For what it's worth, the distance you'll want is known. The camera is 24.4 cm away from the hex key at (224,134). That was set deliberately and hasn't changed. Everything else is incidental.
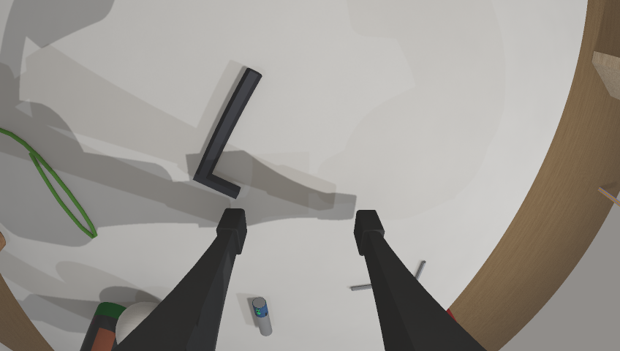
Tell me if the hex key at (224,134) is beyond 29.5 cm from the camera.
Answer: nope
